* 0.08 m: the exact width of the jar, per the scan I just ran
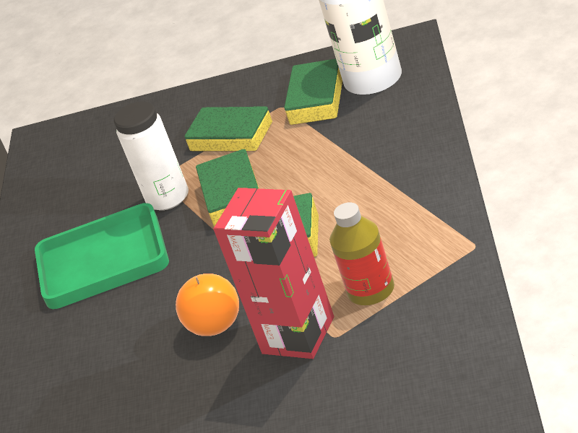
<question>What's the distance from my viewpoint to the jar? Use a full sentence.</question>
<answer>The distance from the camera to the jar is 2.56 m.</answer>
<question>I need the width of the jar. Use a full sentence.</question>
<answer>For the jar, the width is 0.08 m.</answer>
